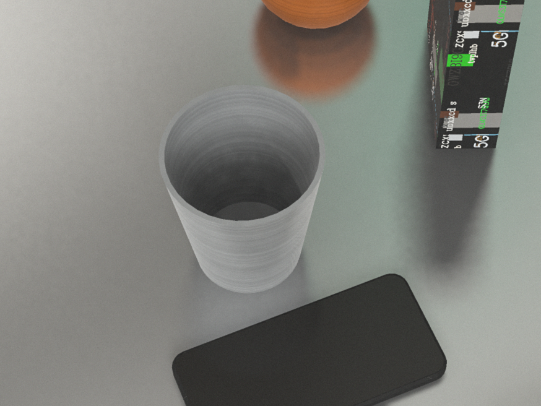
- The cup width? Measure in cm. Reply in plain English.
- Close to 8.4 cm.
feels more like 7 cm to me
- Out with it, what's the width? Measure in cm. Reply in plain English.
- 8.4 cm
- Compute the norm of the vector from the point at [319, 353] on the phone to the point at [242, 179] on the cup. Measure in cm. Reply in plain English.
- Estimated: 11.6 cm.
